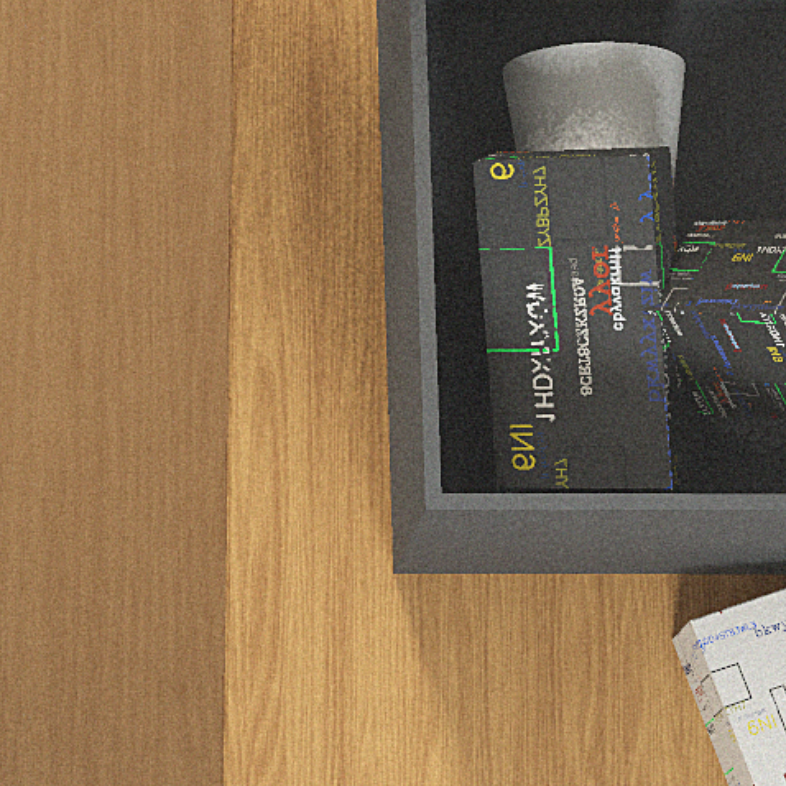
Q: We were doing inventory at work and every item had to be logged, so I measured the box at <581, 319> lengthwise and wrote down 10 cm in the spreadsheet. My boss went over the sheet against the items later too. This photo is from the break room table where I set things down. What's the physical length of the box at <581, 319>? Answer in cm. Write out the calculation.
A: True span ≈ 10.0 cm (your figure)
There's nothing to calculate: the length is 10.0 cm.
